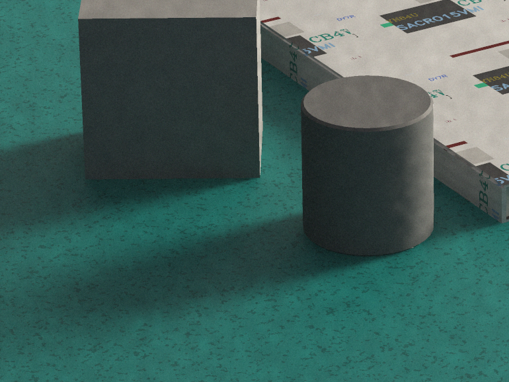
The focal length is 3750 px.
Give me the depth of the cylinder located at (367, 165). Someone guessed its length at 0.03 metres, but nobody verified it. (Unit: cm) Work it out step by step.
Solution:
Actual size ≈ 6.6 cm
Edges: (367, 75), (367, 256)
Size in the image = 256 - 75 = 181 px
Distance from the camera = focal length × actual size / size in the image = 3750 × 6.6 / 181 = 136.7 cm
